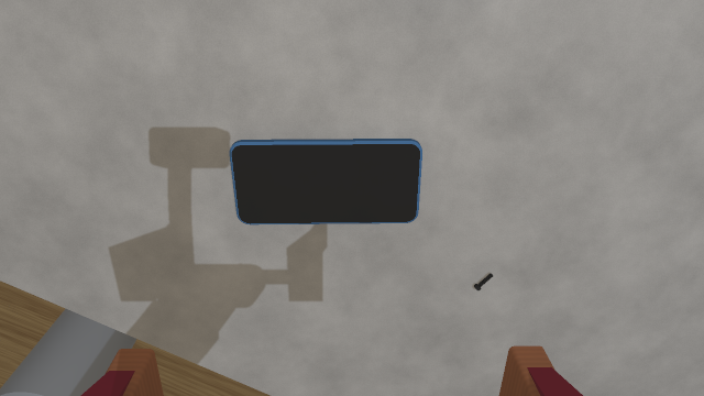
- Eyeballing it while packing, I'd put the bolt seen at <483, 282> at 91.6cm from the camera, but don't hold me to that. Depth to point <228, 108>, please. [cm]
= 34.2
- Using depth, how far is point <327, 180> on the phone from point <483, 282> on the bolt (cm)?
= 16.4
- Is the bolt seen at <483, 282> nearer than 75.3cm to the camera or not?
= yes
